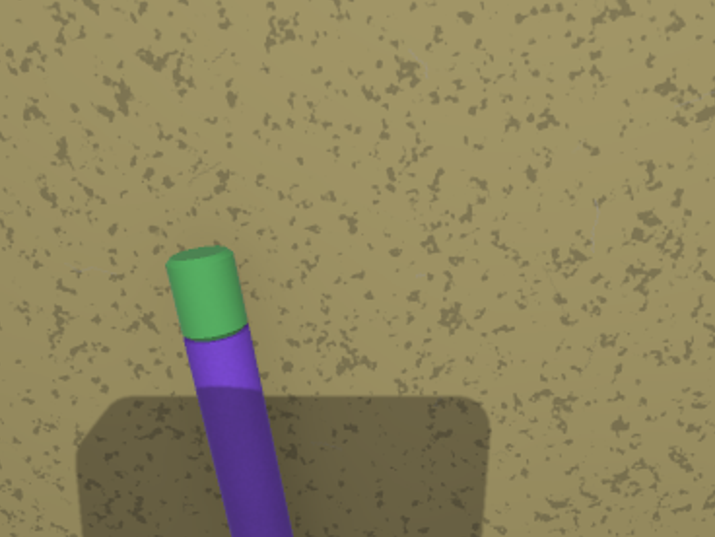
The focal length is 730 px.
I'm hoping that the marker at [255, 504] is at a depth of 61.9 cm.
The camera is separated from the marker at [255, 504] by 13.4 cm.
